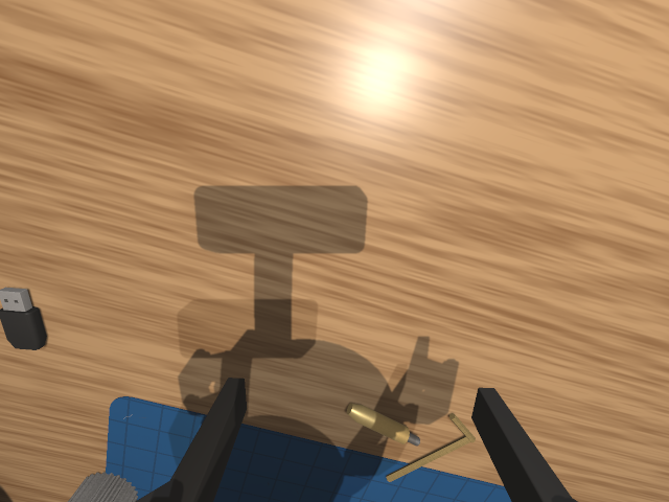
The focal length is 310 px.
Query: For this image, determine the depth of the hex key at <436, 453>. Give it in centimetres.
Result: 20.2 cm
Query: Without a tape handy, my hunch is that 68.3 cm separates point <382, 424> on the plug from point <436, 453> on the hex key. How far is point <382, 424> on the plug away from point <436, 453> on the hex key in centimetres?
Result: 5 cm
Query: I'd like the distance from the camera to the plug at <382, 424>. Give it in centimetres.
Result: 18.7 cm
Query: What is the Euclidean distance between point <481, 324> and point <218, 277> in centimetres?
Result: 14.7 cm
